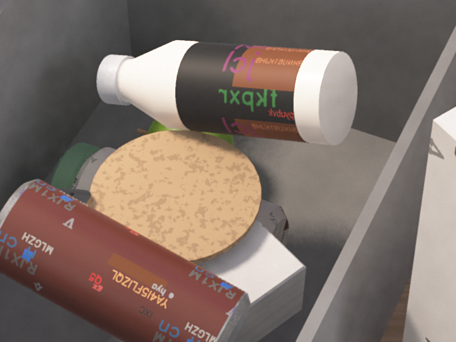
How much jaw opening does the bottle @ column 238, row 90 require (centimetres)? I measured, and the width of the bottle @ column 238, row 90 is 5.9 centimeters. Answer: 5.9 centimeters
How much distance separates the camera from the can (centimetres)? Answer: 82 centimeters
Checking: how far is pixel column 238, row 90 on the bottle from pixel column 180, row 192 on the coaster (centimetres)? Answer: 7.6 centimeters
